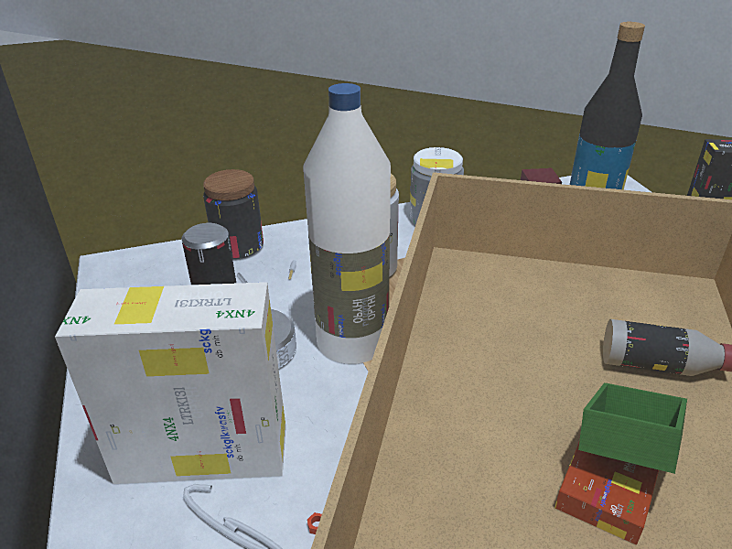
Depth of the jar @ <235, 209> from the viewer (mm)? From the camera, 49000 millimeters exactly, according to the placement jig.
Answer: About 869 millimeters, going by the photo. Is 49000 millimeters a typo?
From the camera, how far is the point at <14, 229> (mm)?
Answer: around 704 millimeters
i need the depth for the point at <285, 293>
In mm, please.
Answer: around 853 millimeters
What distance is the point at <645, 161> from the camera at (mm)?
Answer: around 2789 millimeters
